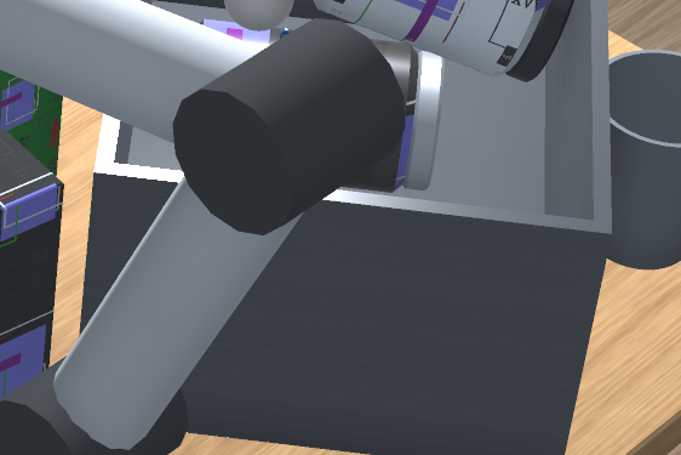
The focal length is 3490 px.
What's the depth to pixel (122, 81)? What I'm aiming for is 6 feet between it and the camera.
The camera is separated from pixel (122, 81) by 4.8 feet.
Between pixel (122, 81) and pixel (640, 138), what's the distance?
The straight-line distance between pixel (122, 81) and pixel (640, 138) is 1.7 feet.
